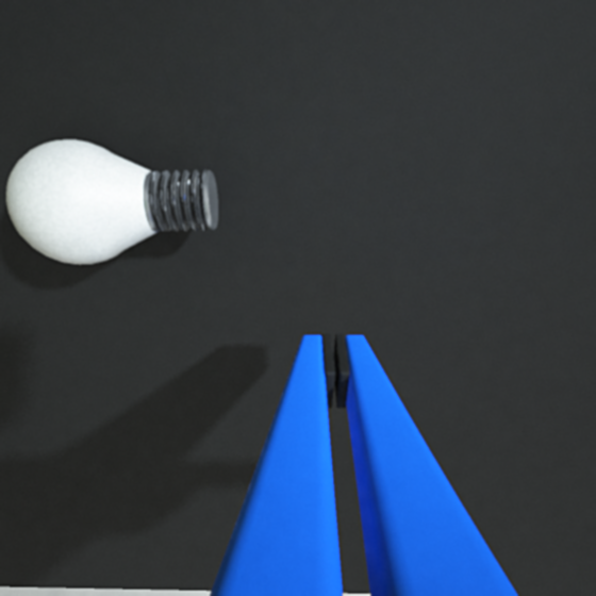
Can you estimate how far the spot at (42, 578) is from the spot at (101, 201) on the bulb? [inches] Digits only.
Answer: 10.9
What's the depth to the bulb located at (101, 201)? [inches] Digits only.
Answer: 3.4
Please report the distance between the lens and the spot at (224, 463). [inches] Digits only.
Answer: 7.2
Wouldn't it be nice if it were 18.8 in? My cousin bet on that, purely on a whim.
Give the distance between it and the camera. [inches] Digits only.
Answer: 7.2
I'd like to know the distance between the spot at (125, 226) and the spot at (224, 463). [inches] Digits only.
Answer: 5.1
